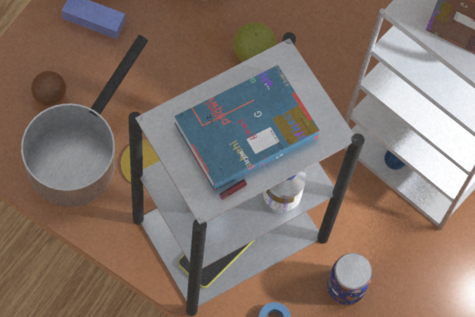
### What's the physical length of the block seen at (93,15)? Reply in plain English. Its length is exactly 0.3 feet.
The longest visible dimension of the block seen at (93,15) is 0.3 feet.

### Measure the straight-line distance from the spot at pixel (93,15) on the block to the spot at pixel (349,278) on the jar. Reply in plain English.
The spot at pixel (93,15) on the block and the spot at pixel (349,278) on the jar are 1.7 feet apart.

